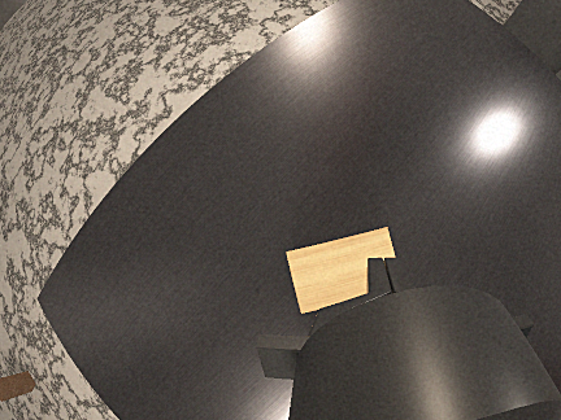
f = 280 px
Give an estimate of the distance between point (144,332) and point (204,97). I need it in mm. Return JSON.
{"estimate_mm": 241}
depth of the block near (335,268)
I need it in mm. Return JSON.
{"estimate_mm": 173}
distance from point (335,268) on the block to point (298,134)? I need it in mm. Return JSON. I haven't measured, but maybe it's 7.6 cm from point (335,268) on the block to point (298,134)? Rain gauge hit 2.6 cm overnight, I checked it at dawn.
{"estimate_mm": 136}
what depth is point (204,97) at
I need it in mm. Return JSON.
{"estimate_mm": 271}
